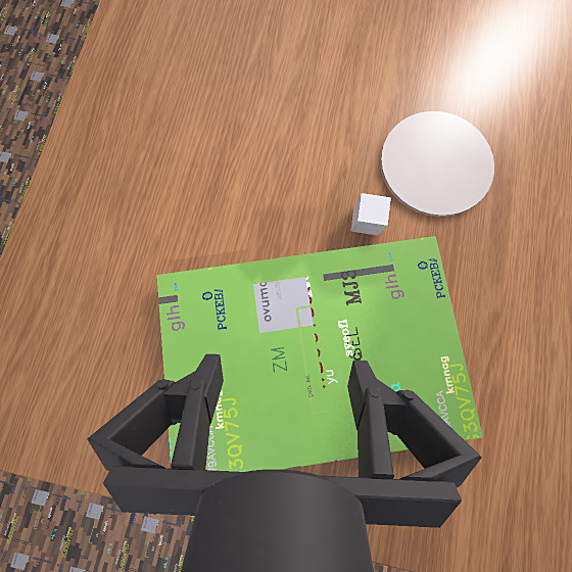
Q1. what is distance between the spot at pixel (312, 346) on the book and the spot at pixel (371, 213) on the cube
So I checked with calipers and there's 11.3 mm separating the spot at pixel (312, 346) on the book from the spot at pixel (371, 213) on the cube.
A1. That 11.3 mm doesn't fit this picture. I'd estimate 11.3cm.

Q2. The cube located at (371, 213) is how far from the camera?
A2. 21.3cm

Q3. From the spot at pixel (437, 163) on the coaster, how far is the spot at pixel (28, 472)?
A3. 41.5cm

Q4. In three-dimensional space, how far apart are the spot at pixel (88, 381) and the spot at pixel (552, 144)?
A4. 45.1cm

